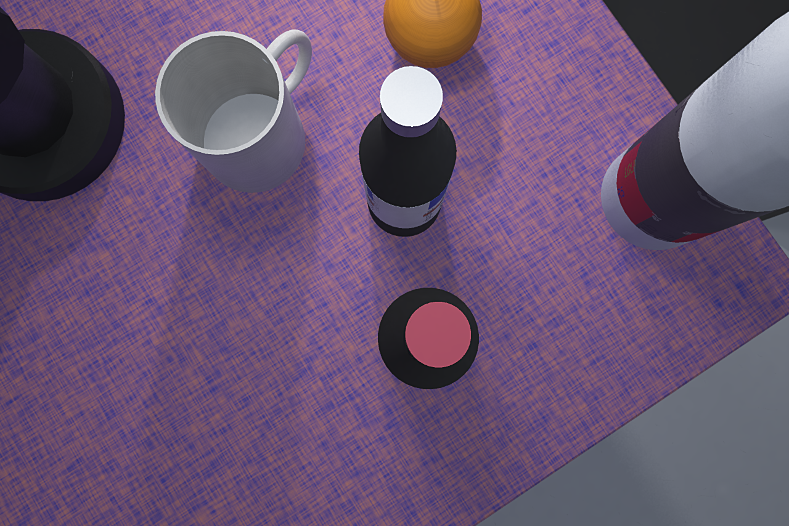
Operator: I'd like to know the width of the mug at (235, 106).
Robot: ~0.094 m.
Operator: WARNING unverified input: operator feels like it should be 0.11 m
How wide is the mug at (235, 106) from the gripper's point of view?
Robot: ~0.094 m.
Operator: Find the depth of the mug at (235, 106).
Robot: ~0.564 m.
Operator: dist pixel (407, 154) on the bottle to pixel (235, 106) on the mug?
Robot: ~0.246 m.
